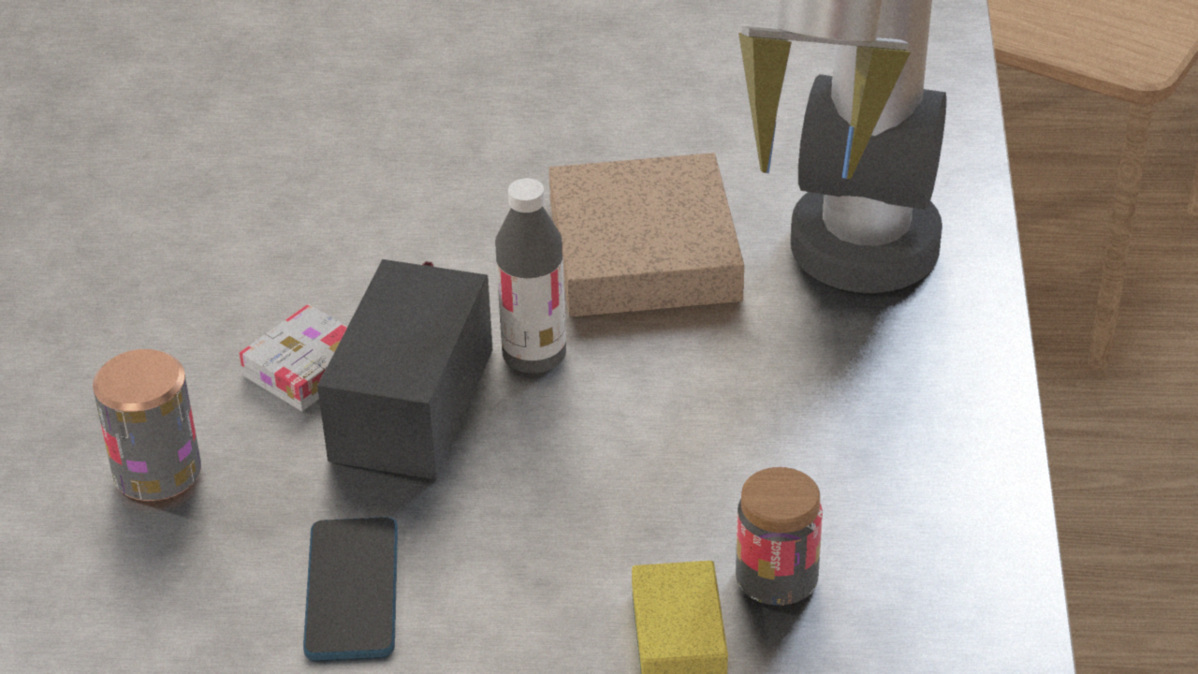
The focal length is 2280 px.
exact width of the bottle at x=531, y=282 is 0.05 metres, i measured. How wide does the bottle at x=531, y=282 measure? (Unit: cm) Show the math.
Actual size = 5.0 cm (your figure)
There's nothing to calculate: the width is 5.0 cm.
